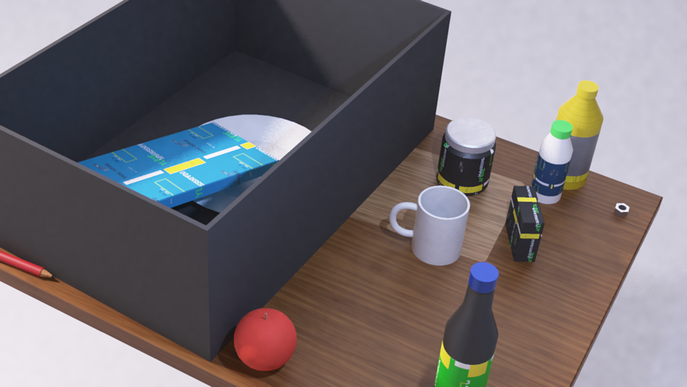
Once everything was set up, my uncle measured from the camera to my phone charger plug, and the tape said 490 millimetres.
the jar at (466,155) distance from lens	1507 millimetres.
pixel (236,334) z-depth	1253 millimetres.
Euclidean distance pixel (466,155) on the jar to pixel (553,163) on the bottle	128 millimetres.
